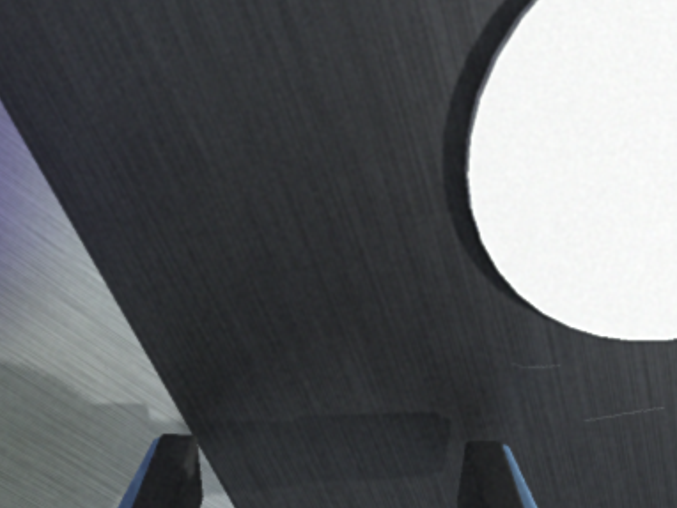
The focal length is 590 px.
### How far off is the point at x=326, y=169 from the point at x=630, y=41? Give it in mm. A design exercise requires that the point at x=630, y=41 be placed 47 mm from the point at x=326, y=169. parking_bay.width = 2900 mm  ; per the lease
59 mm

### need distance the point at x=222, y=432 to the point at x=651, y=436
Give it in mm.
108 mm

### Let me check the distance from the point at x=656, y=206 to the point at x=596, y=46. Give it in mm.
35 mm

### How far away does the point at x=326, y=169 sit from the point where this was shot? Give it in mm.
120 mm

